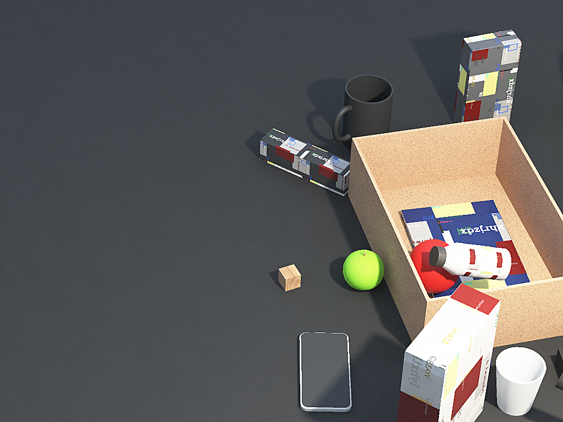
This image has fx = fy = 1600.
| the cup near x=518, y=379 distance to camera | 2.29 m |
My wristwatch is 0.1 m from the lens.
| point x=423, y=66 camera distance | 2.9 m |
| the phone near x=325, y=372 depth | 2.32 m |
